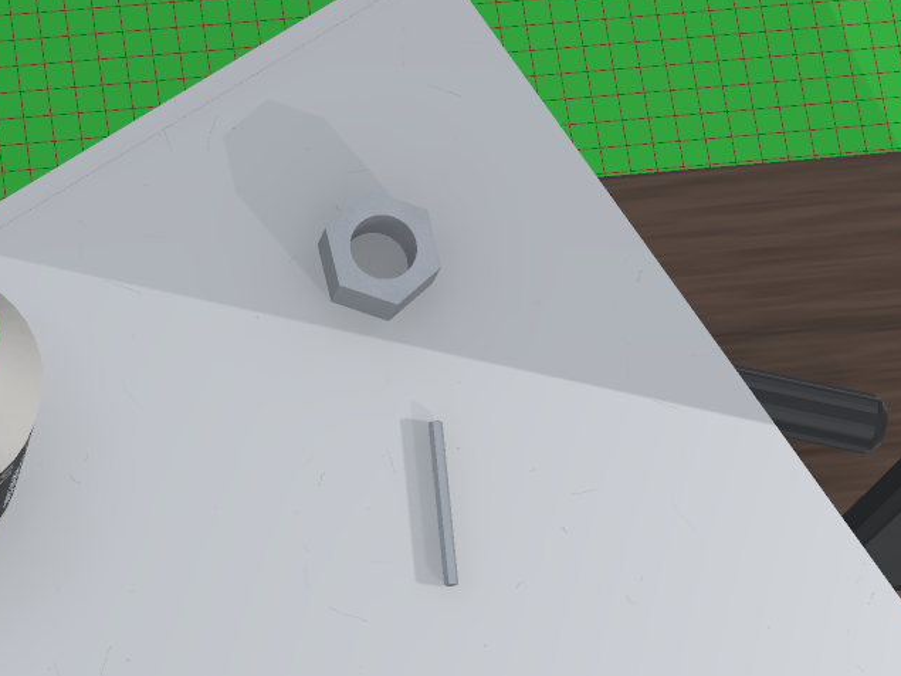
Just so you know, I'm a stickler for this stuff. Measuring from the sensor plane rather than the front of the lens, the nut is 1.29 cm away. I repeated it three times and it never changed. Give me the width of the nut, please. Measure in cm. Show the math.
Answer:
1.29 cm can't be right, so I'll go by the picture.
Distance from the camera ≈ 129.3 cm
Endpoints: (321, 236), (436, 274)
Size in pixels = √((436 - 321)² + (274 - 236)²) = 121 px
Focal length ≈ 4300 px
Real size = distance from the camera × size in pixels / focal length = 129.3 × 121 / 4300 = 3.6 cm
